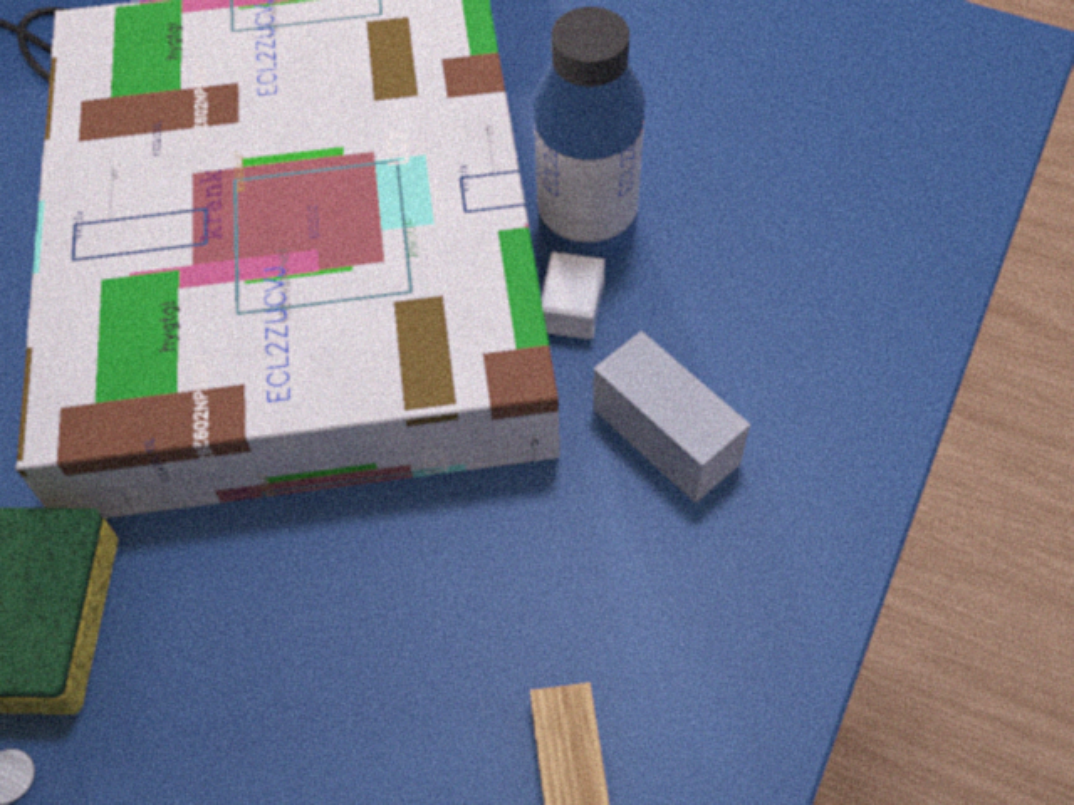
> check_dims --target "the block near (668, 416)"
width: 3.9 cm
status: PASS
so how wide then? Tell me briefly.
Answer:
3.9 cm wide.
